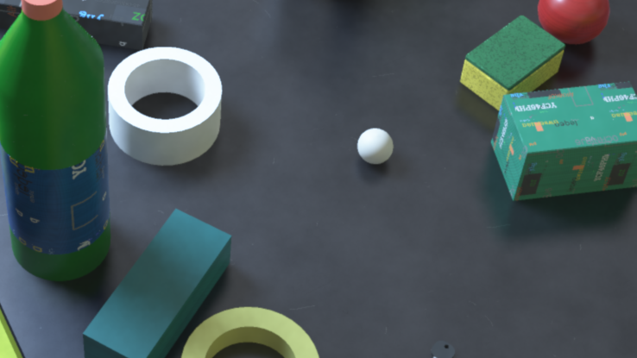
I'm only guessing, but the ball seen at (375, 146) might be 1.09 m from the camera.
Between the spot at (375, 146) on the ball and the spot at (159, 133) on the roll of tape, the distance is 0.2 m.
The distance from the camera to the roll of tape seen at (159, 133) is 1.32 m.
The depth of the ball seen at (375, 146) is 1.33 m.
